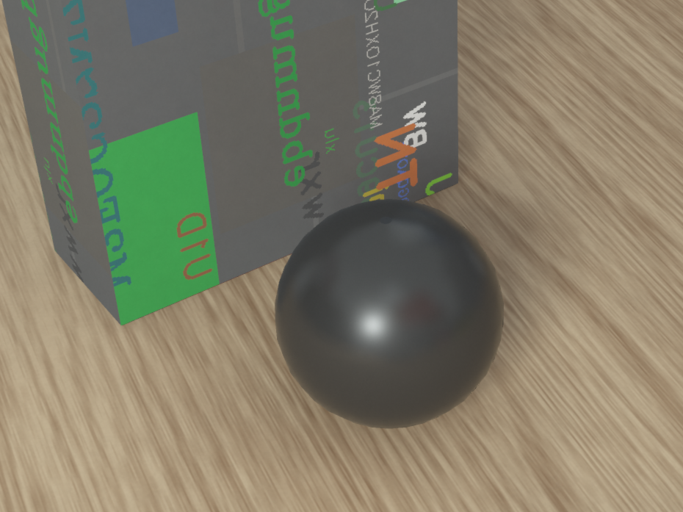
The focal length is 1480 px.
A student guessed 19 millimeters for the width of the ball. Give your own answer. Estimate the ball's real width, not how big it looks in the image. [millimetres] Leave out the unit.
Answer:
39
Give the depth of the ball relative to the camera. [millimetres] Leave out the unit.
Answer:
238
